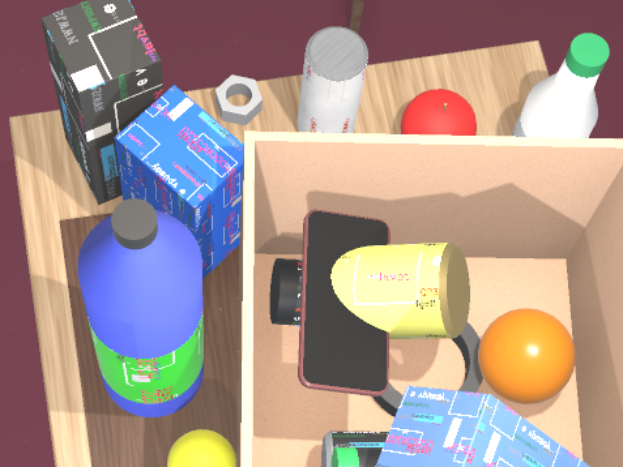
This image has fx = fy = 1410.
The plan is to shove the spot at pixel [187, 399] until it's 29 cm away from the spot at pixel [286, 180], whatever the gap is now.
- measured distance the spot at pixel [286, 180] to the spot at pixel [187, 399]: 21 cm
